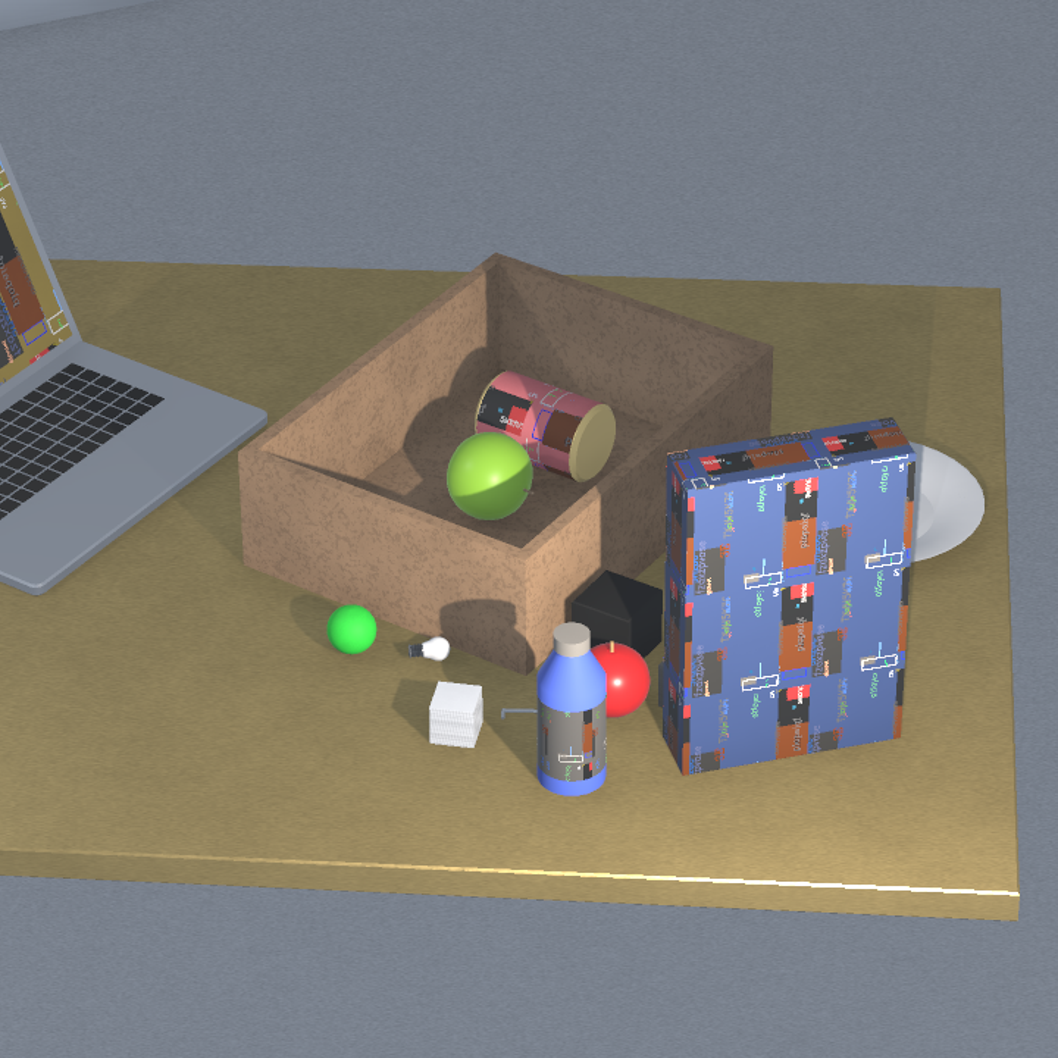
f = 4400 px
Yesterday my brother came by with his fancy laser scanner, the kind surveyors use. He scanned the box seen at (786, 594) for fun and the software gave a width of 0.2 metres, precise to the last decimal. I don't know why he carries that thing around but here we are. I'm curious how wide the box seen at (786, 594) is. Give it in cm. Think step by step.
Real span ~ 20.0 cm (given)
So the width is 20.0 cm.
